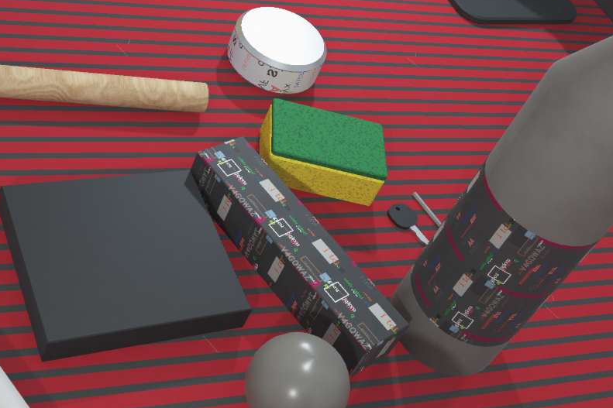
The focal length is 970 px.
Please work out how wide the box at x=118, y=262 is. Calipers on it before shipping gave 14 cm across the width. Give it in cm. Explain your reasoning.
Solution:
True span ≈ 14.0 cm (your figure)
Answer: 14.0 cm
